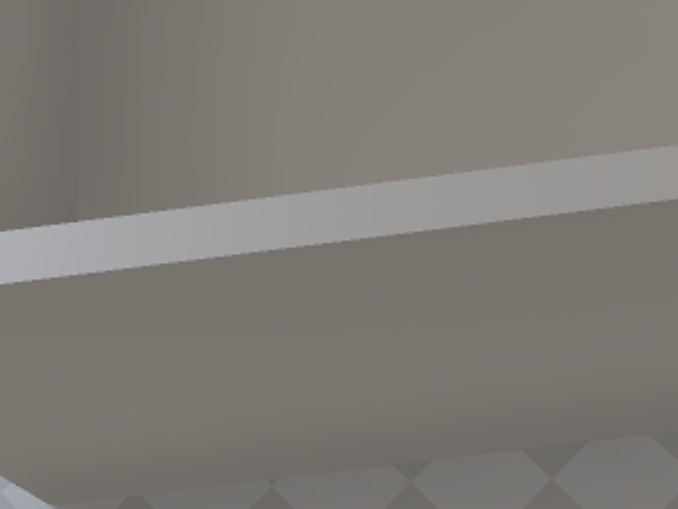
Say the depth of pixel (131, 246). I'd say 0.131m.
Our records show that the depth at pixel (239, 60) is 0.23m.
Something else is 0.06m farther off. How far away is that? It works out to 0.29m.
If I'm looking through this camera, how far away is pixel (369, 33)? 0.228m.
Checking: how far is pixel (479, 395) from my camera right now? 0.174m.
